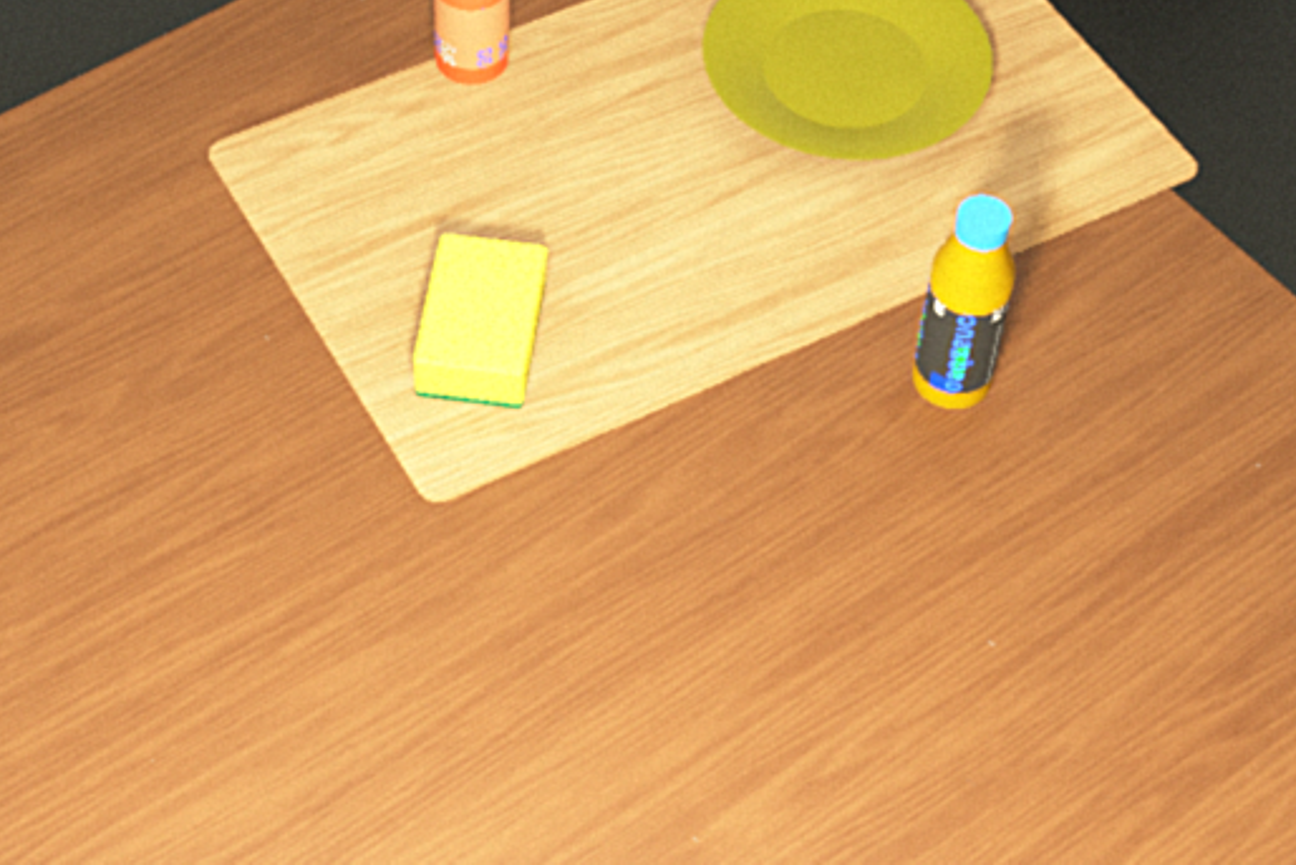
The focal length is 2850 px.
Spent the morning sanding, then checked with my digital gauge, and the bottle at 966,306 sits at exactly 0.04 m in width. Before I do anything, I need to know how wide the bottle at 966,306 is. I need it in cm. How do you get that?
True size ≈ 4.0 cm, as given
There's nothing to calculate: the width is 4.0 cm.
